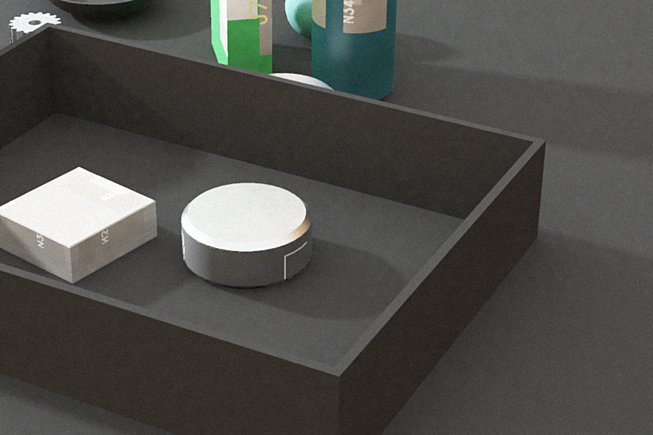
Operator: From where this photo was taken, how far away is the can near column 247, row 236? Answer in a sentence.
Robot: The camera is 40.6 inches from the can near column 247, row 236.
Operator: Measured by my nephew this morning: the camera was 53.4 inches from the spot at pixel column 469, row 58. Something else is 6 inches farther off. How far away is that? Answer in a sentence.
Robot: That would be 59.4 inches.
